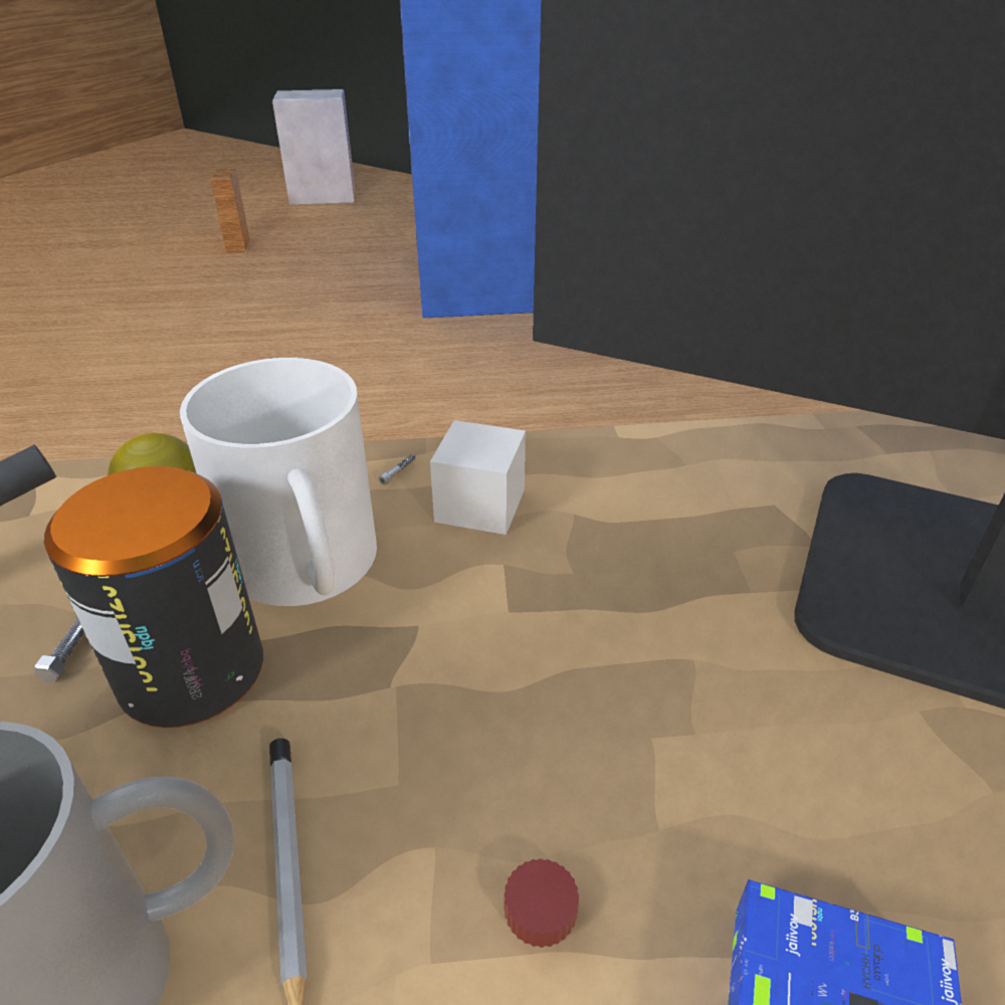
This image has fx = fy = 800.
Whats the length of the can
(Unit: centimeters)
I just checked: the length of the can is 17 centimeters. 17 centimeters
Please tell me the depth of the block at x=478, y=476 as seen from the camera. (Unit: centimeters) 66 centimeters
